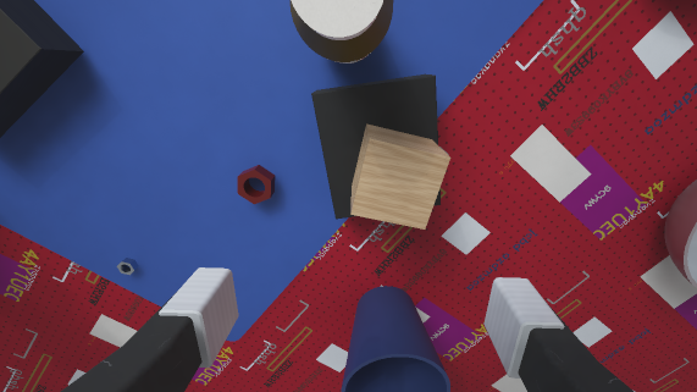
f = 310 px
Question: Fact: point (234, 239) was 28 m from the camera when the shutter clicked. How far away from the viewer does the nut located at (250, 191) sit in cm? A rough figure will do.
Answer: It's about 26 cm away.

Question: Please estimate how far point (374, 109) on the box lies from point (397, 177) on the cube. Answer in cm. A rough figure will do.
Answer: roughly 6 cm

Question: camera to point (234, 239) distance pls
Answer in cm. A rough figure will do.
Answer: Roughly 28 cm. The 28 m figure must have the wrong number or unit.

